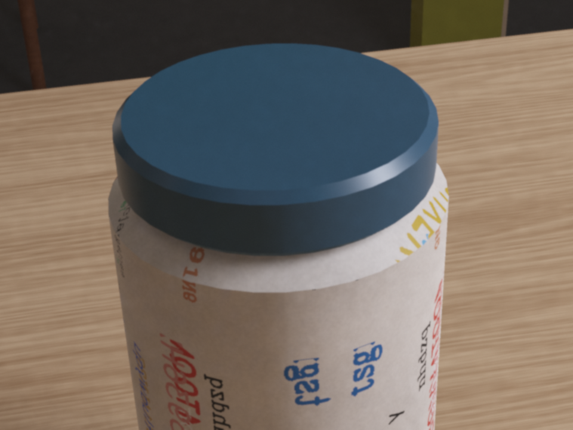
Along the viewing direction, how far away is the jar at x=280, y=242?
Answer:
roughly 8.2 inches
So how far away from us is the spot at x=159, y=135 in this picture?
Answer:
roughly 8.8 inches
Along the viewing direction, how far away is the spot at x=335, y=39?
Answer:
roughly 99.5 inches
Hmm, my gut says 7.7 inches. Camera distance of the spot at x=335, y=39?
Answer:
roughly 99.5 inches
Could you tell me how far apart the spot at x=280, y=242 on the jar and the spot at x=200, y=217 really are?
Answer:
roughly 0.6 inches
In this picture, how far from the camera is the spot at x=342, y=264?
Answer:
roughly 8.4 inches
